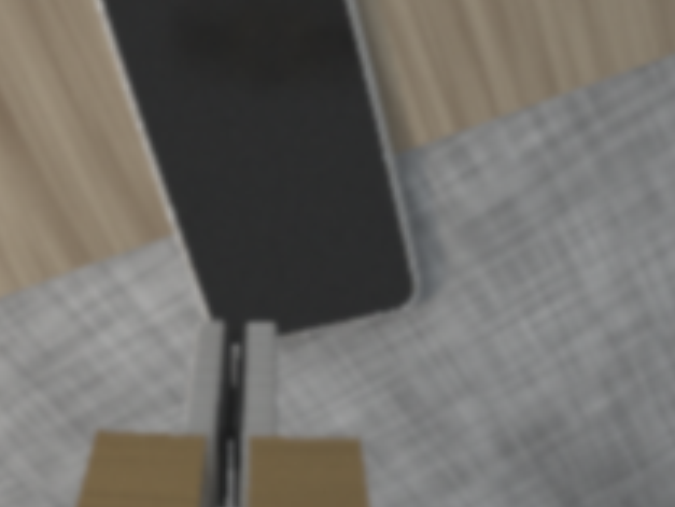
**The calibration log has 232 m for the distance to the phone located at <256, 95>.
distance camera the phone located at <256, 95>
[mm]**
About 232 mm, going by the photo. Is 232 m a typo?

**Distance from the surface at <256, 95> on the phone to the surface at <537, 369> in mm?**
145 mm

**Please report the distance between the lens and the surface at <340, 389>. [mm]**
293 mm

